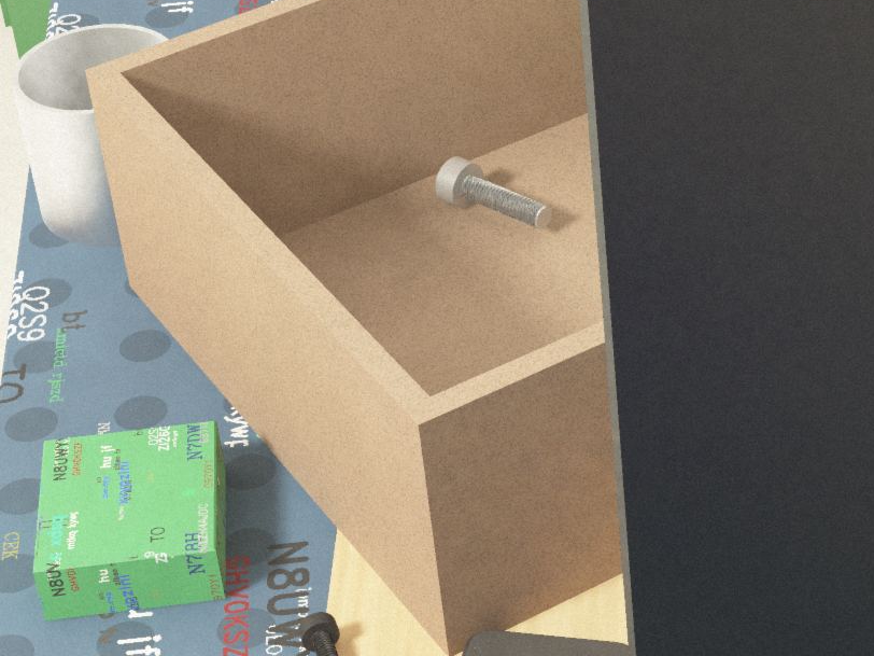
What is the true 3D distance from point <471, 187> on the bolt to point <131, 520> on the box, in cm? about 26.7 cm
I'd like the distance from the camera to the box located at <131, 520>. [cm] about 110.2 cm
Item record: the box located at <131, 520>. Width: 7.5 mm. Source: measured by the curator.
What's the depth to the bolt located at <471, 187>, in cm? about 129.4 cm
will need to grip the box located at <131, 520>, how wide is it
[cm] 7.5 mm can't be right. It looks like about 7.5 cm.
